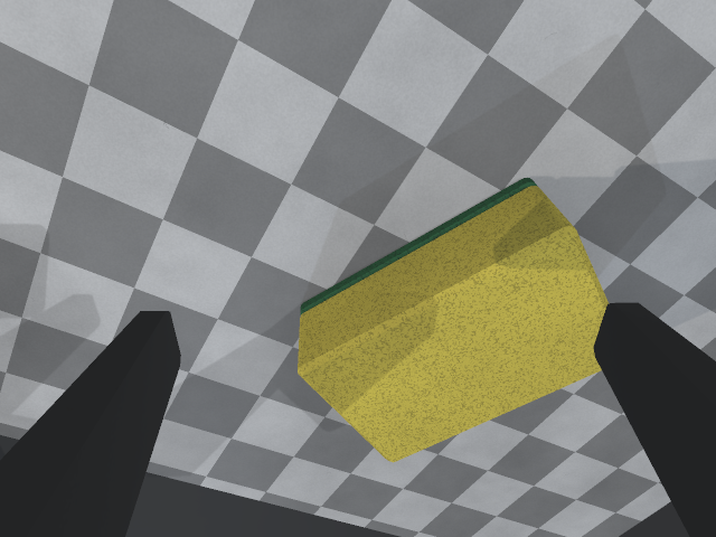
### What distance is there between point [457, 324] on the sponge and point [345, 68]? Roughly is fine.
9 centimeters

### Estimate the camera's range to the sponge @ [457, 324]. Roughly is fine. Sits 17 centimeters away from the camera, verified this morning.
17 centimeters

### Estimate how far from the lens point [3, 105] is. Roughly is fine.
16 centimeters

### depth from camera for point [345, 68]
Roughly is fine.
16 centimeters

